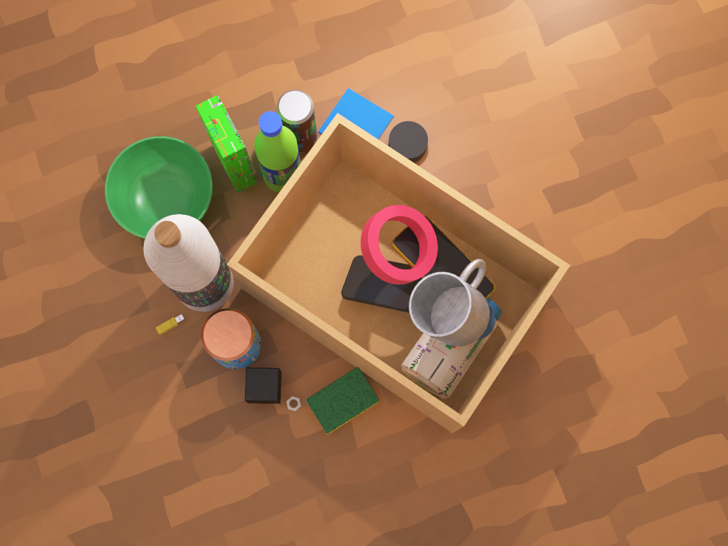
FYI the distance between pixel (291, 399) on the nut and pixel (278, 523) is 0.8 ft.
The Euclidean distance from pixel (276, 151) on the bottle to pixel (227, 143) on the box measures 0.3 ft.
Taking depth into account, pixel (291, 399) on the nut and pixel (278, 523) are 0.8 ft apart.
